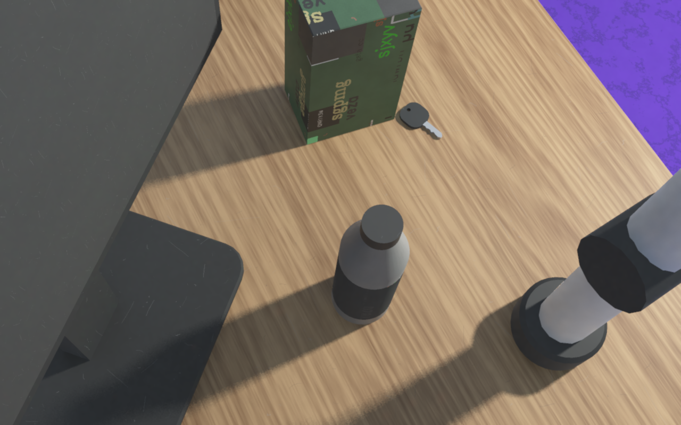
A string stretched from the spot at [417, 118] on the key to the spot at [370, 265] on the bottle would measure 25.1 cm.
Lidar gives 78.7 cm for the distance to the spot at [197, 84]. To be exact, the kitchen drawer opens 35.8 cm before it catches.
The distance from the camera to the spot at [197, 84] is 78.7 cm.
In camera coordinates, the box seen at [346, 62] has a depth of 65.6 cm.
